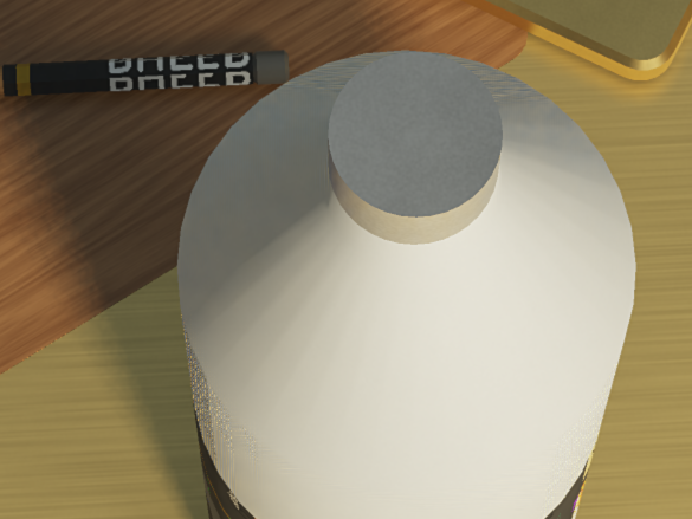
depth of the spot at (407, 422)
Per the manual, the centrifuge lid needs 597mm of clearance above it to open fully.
Looks like 692mm.

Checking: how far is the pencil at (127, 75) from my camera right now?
Roughly 967mm.

